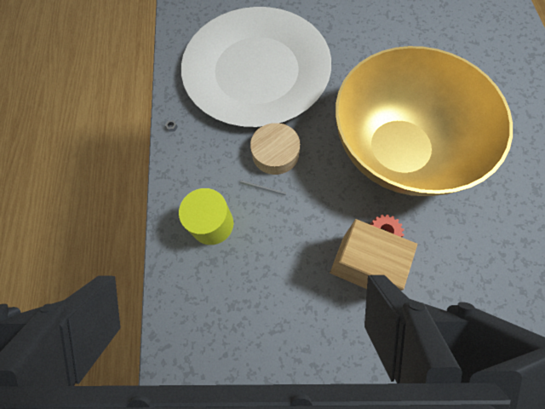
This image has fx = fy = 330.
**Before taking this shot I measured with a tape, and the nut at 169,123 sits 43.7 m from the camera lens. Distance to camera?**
About 43.7 cm, going by the photo. Is 43.7 m a typo?

